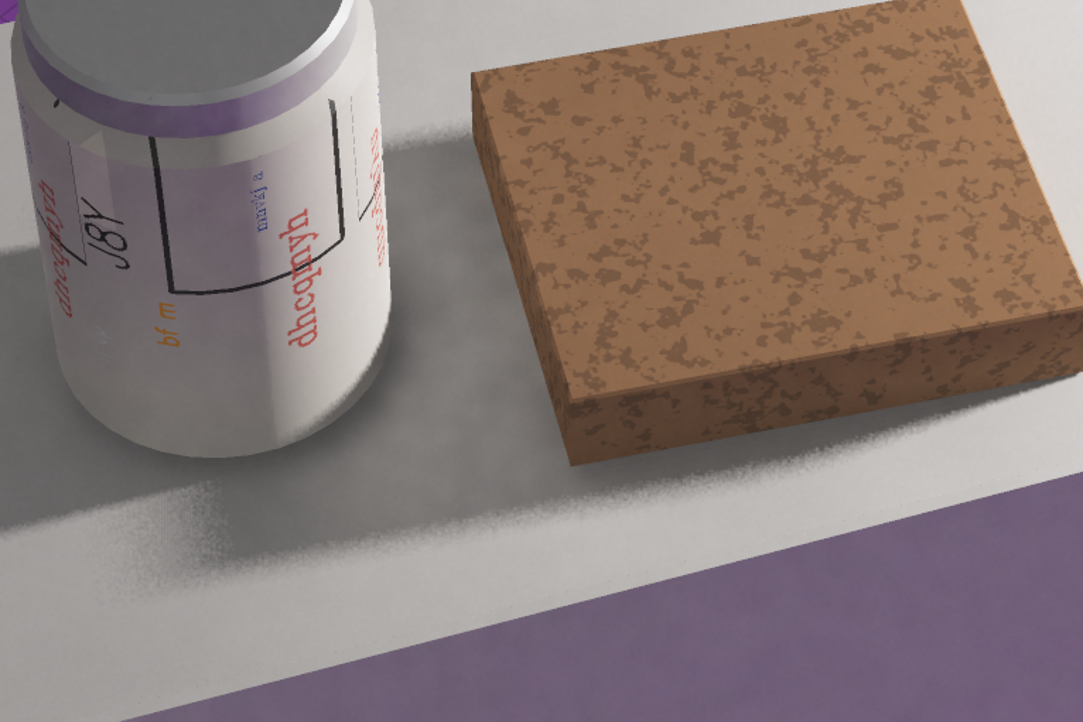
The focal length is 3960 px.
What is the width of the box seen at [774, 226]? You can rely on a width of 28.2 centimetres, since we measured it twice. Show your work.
True size ≈ 28.2 cm (given)
Answer: 28.2 cm
